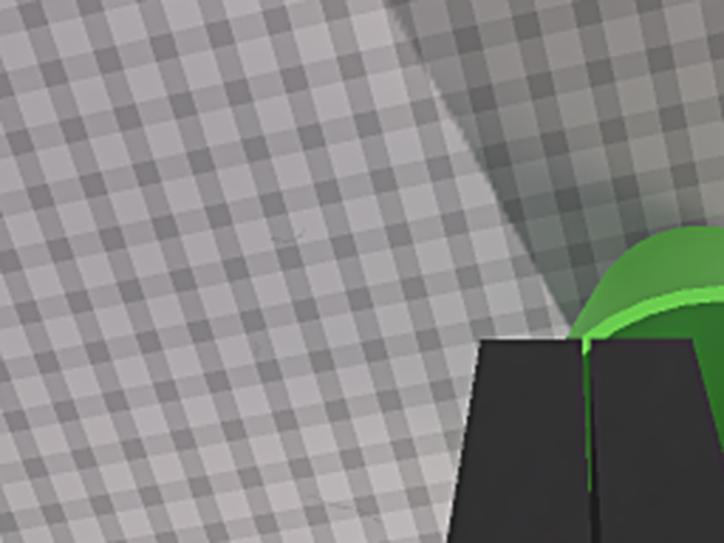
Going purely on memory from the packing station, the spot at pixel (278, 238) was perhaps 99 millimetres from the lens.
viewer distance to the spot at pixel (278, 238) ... 329 millimetres.
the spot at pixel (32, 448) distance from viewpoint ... 367 millimetres.
